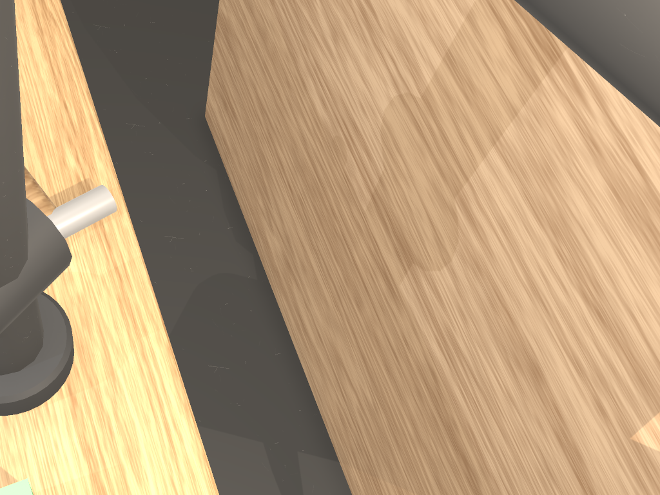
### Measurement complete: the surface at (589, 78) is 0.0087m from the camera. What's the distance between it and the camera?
About 0.603m, going by the photo. Is 0.0087m a typo?

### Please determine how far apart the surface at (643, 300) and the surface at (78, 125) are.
0.526m.

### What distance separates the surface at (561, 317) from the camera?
0.699m.

